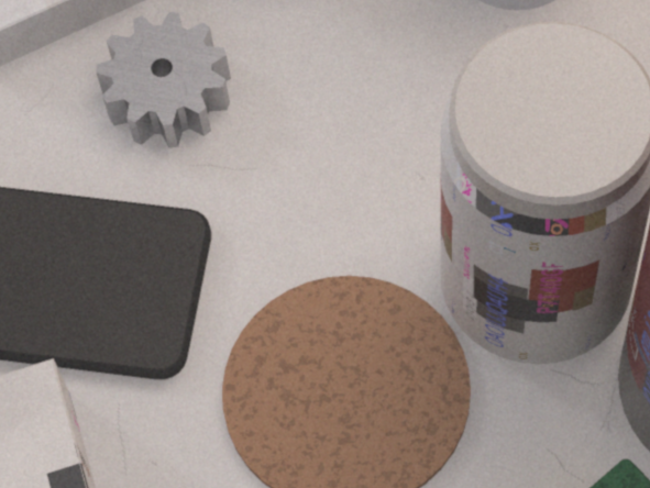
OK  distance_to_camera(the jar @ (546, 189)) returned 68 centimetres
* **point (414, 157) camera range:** 85.8 centimetres
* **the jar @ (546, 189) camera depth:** 68 centimetres
